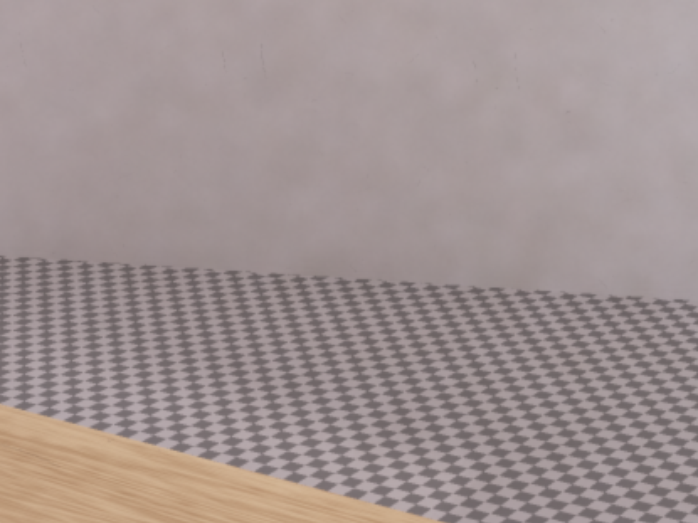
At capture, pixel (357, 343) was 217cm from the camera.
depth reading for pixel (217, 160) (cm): 237
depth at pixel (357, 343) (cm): 217
